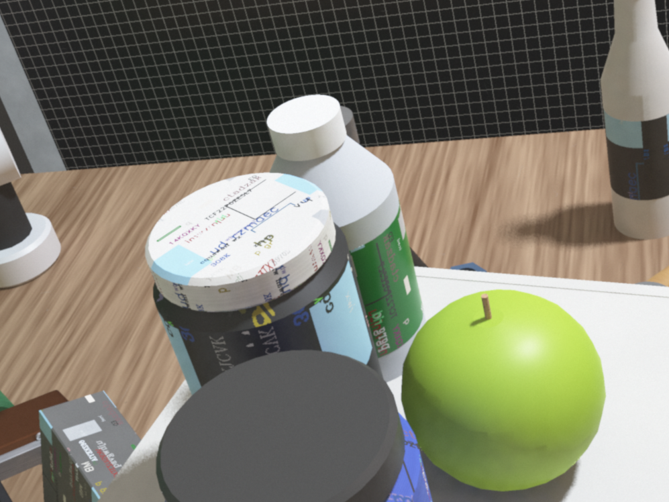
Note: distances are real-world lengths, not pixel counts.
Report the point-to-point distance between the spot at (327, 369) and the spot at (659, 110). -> 0.594 m
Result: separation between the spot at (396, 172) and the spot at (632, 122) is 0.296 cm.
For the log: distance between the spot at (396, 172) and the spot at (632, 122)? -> Roughly 0.296 m. The 0.296 cm figure must have the wrong number or unit.
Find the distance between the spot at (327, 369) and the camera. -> 0.328 m
